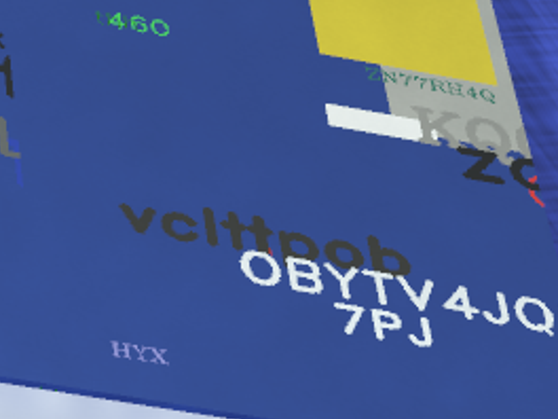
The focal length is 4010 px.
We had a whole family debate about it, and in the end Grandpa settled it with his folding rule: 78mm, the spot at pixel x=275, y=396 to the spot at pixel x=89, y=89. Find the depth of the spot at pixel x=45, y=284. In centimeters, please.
65.6
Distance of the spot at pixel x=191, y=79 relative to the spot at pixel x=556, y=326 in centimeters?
8
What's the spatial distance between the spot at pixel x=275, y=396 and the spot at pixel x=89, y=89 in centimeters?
7.8
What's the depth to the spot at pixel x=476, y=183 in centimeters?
71.6
